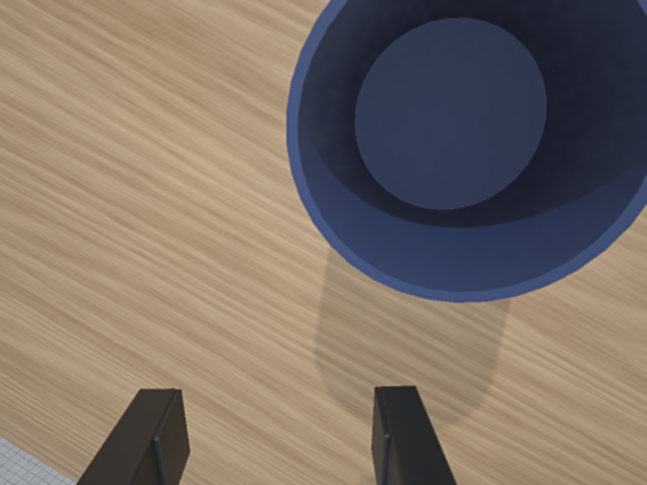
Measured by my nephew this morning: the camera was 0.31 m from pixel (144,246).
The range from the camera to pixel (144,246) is 0.31 m.
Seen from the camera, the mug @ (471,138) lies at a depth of 0.228 m.
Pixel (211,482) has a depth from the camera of 0.376 m.
